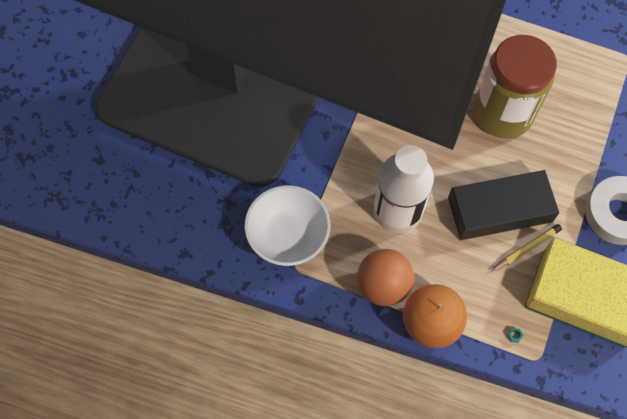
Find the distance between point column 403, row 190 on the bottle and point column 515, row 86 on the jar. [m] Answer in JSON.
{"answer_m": 0.155}
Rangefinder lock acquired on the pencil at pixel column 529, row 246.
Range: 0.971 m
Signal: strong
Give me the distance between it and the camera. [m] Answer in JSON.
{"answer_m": 0.971}
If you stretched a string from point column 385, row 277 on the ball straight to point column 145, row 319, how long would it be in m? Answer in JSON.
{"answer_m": 1.08}
